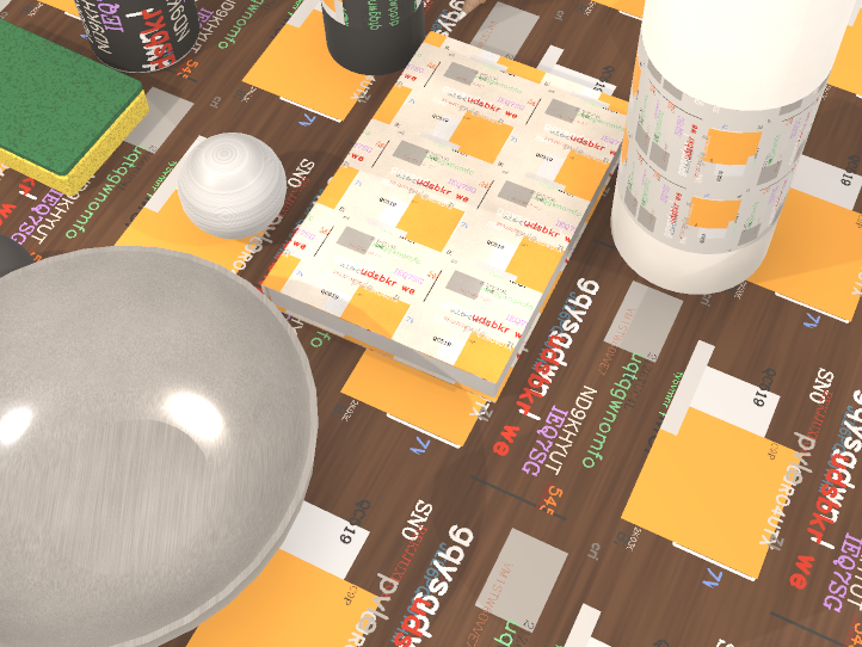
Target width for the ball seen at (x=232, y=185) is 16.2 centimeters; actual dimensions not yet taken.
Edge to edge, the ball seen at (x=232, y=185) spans 5.5 centimeters.
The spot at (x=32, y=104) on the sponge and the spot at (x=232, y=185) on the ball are 14.5 centimeters apart.
